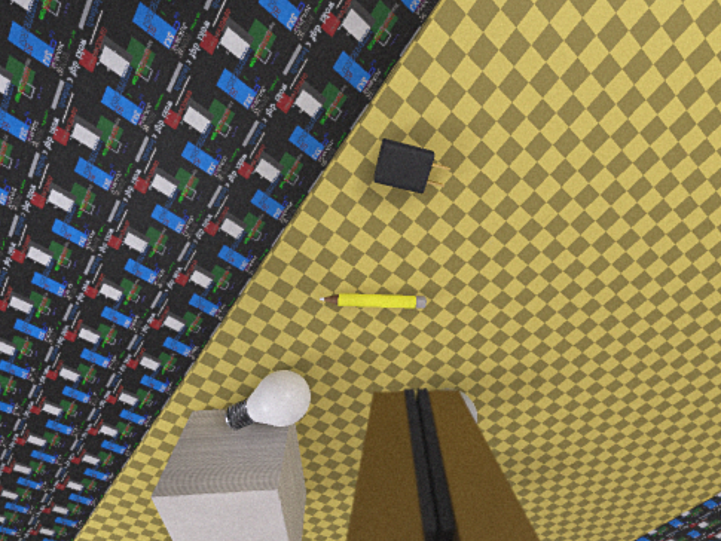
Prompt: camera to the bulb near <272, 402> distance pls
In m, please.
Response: 0.33 meters

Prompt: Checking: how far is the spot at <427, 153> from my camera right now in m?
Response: 0.276 meters

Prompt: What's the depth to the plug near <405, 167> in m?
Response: 0.278 meters

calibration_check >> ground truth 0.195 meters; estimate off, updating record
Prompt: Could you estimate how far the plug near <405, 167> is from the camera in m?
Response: 0.195 meters

